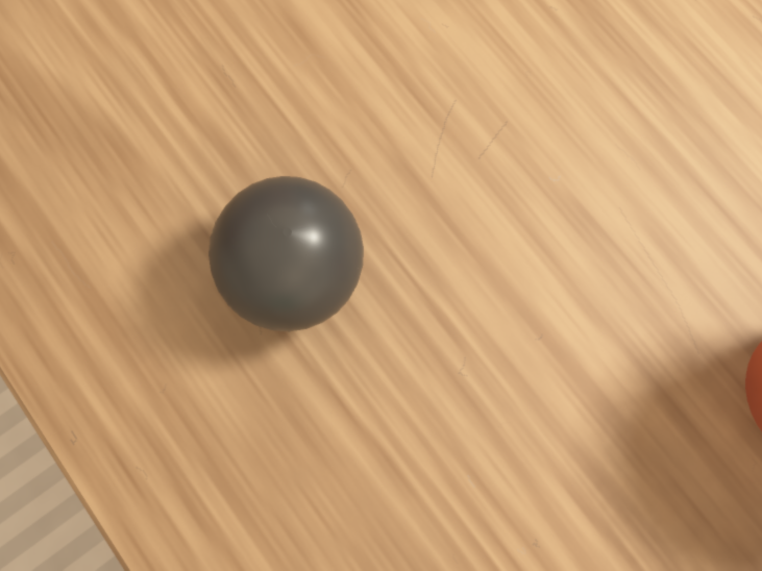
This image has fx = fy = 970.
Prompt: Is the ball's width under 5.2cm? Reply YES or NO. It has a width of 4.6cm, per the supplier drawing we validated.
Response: YES

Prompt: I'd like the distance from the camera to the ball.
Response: Approx. 27.7cm

